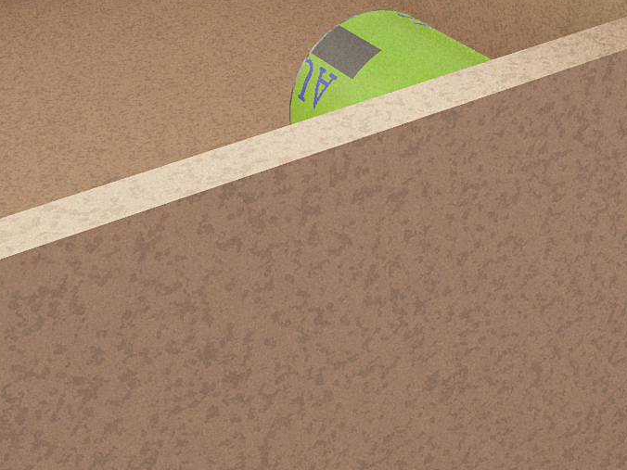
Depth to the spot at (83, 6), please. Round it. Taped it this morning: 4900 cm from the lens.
Roughly 57 cm. The 4900 cm figure must have the wrong number or unit.
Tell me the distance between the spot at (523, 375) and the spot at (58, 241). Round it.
about 9 cm
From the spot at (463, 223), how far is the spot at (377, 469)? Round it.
about 4 cm
